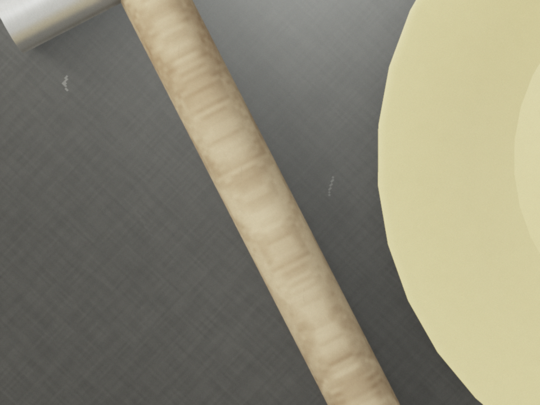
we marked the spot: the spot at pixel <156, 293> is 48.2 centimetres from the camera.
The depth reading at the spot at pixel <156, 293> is 48.2 centimetres.
